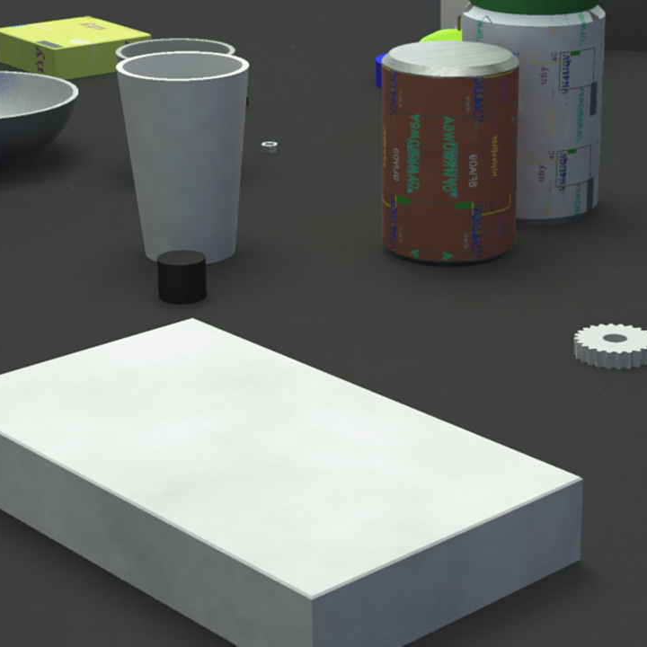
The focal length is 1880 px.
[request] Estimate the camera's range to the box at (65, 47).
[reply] About 140.5 cm.
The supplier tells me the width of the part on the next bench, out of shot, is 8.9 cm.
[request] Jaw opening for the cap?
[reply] About 2.4 cm.
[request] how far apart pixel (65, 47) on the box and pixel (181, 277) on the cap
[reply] About 51.6 cm.
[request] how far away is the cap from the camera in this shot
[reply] About 95.1 cm.
